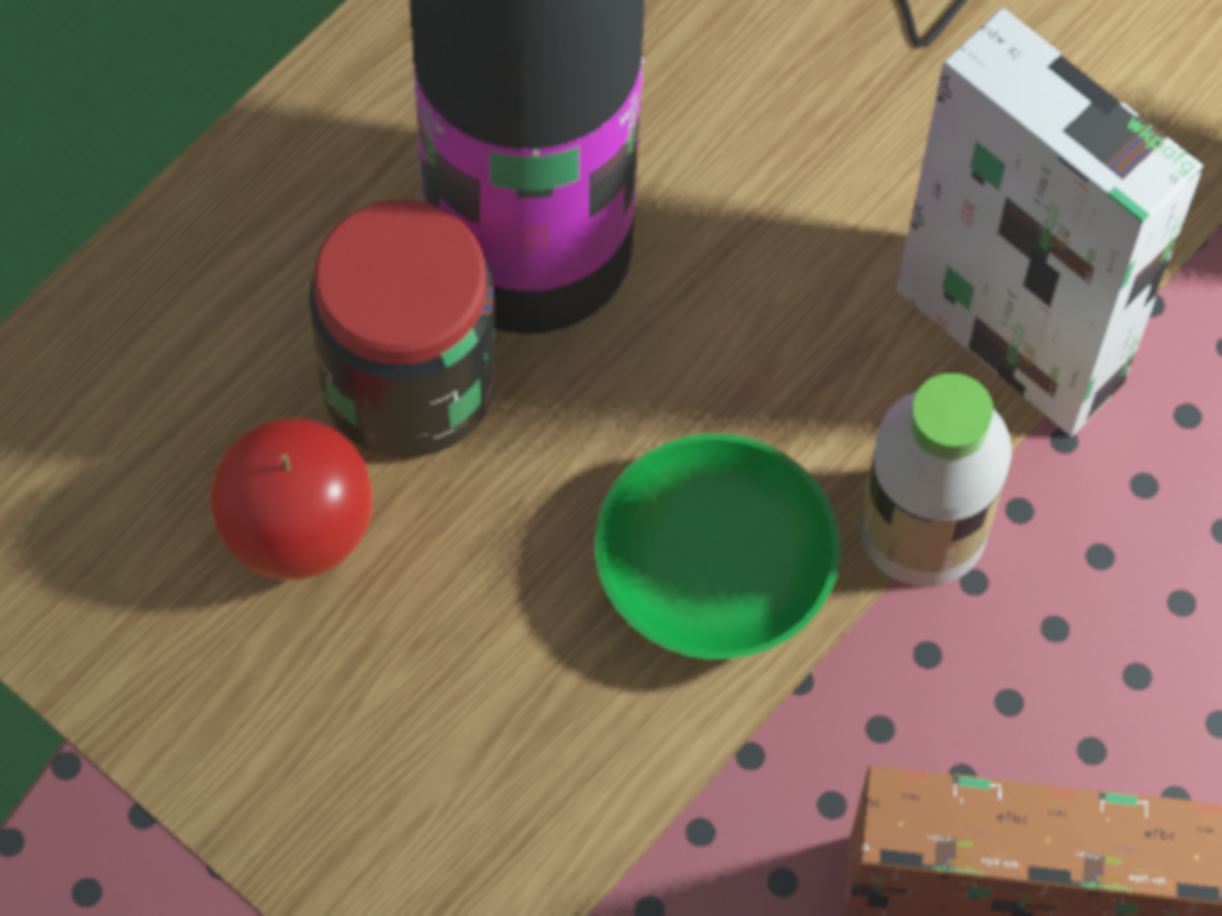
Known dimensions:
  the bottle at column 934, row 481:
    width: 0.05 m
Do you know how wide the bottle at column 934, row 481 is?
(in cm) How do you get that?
Physical size = 5.0 cm, as given
There's nothing to calculate: the width is 5.0 cm.
